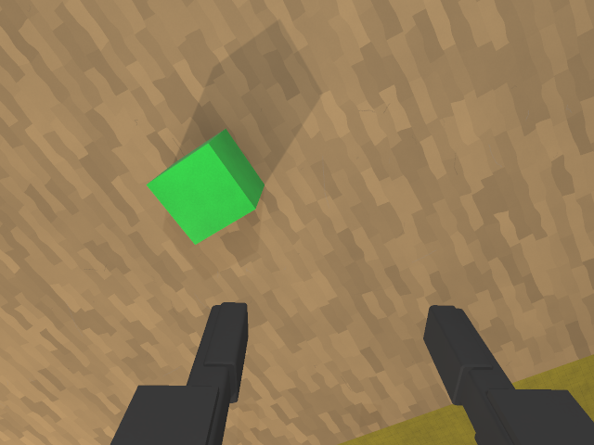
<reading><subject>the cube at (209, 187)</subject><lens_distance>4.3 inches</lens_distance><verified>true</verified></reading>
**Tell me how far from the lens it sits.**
4.3 inches

